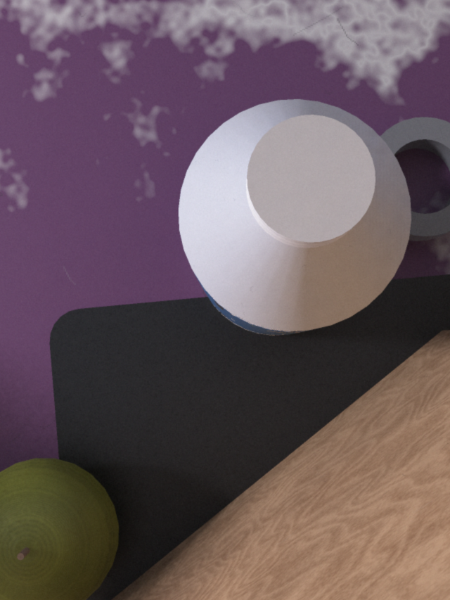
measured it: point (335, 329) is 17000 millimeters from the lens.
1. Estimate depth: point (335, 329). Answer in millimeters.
That 17000 millimeters doesn't fit this picture. I'd estimate 424 millimeters.
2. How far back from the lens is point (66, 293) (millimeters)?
427 millimeters.
